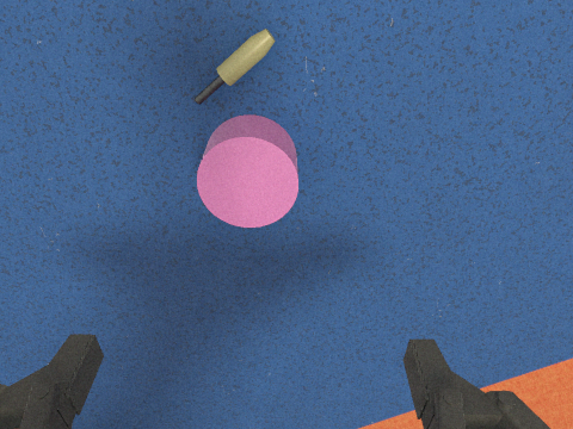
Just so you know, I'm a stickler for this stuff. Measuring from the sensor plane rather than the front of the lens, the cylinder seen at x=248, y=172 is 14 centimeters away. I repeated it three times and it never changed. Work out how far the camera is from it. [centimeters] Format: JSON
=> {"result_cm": 14}
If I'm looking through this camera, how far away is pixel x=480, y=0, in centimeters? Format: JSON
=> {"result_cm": 13.3}
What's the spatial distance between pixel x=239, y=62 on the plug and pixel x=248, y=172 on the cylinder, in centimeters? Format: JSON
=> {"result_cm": 3.4}
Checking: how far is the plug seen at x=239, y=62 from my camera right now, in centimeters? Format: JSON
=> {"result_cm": 13.5}
